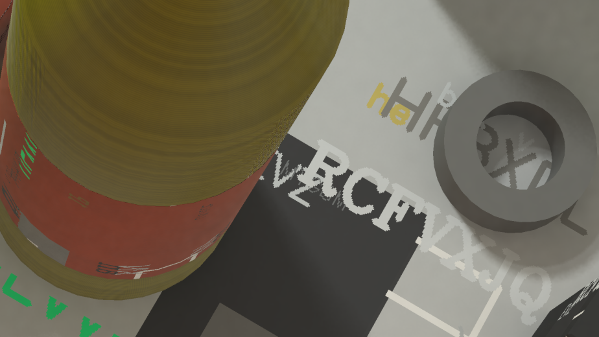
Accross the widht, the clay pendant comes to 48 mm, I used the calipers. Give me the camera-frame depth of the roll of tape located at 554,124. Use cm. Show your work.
Physical size ≈ 5.8 cm
Edges: (457, 209), (573, 93)
Size in pixels = √((573 − 457)² + (209 − 93)²) = 164 px
Focal length ≈ 2590 px
Distance = focal length × physical size / size in pixels = 2590 × 5.8 / 164 = 91.6 cm
